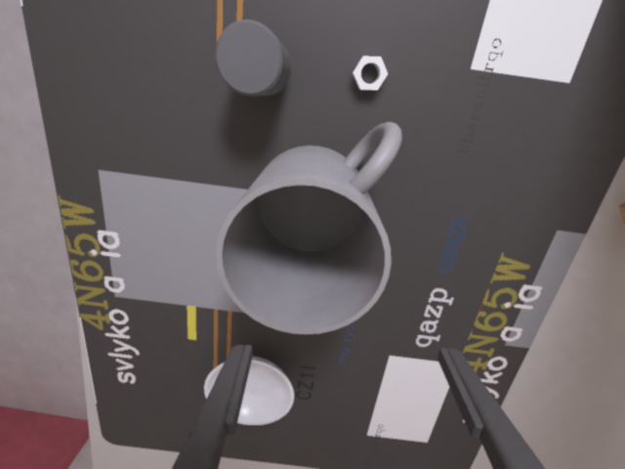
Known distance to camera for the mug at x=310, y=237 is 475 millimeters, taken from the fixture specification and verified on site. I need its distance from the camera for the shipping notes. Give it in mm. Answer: 475 millimeters
